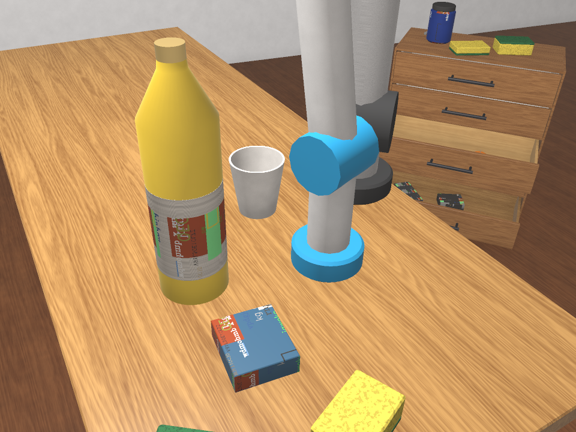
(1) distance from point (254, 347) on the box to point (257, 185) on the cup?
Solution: It's about 0.27 m.
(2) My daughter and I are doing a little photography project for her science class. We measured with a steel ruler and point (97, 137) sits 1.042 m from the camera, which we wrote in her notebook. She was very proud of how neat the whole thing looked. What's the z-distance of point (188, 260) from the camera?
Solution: Depth: 0.637 m.
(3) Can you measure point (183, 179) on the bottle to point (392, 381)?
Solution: 0.31 m
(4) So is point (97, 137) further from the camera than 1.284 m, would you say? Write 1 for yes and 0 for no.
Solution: 0
